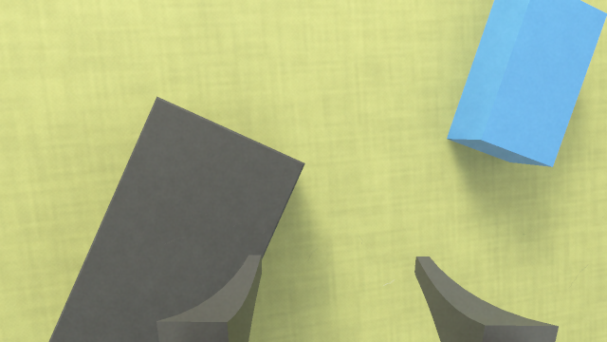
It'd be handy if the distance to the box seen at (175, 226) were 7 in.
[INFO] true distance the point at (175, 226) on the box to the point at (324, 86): 4.2 in
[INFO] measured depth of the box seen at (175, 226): 6.1 in
